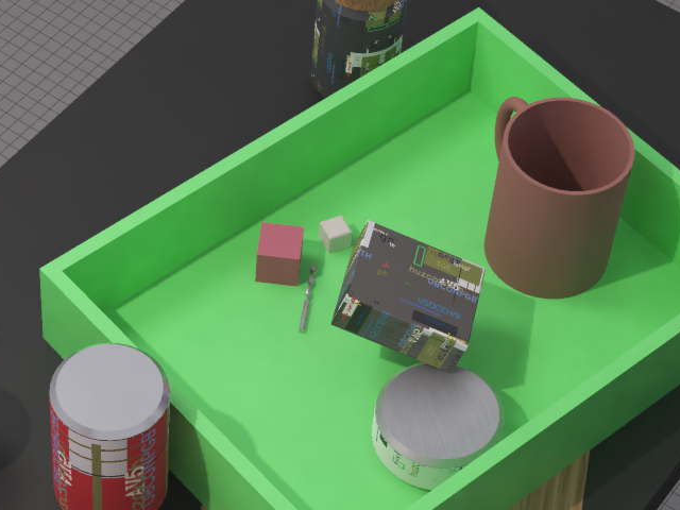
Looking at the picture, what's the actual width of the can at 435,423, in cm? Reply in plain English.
Just about 9 cm.

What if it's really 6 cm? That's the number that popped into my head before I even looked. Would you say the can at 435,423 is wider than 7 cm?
yes

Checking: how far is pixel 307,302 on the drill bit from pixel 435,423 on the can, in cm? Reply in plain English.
Around 15 cm, point to point.

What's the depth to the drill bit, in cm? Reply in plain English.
The depth is 159 cm.

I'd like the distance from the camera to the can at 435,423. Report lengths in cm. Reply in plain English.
Approximately 149 cm.

